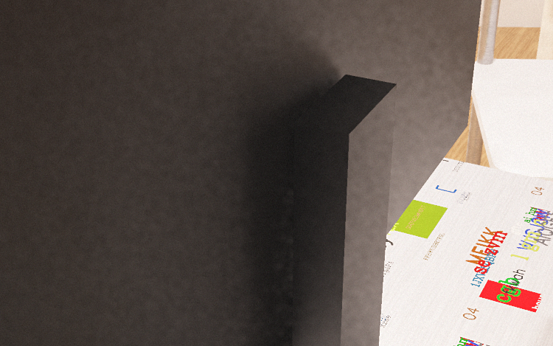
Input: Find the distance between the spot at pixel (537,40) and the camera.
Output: 119.6 inches.
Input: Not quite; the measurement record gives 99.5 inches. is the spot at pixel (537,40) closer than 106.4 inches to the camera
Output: Yes.
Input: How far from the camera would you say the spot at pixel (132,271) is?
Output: 10.3 inches.
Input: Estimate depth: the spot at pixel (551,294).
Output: 25.1 inches.
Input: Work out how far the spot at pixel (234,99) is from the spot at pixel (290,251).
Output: 3.5 inches.
